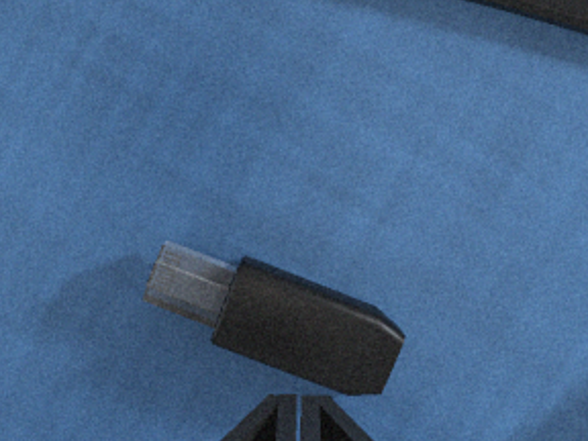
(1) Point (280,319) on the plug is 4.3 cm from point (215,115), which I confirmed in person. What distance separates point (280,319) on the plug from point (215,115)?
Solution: 4.3 cm.
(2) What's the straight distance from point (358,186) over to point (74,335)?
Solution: 6.6 cm.
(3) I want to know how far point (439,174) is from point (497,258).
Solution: 2.1 cm.
